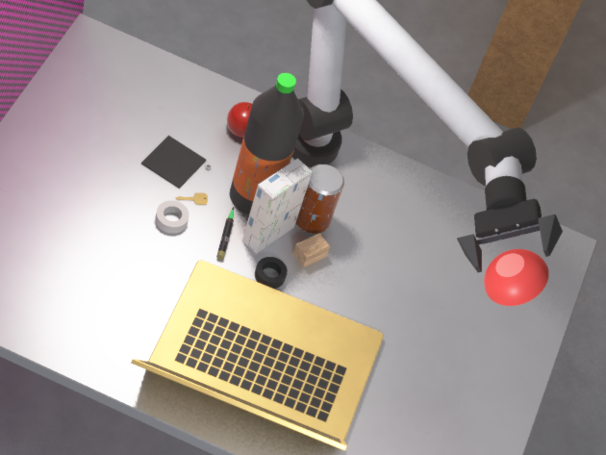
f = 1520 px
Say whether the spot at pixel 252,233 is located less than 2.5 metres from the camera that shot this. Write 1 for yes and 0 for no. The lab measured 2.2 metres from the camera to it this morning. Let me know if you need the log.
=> 1
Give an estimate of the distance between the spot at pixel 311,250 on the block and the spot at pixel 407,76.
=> around 0.3 metres
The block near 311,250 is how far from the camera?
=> around 2.21 metres
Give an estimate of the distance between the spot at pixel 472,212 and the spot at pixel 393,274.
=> around 0.19 metres
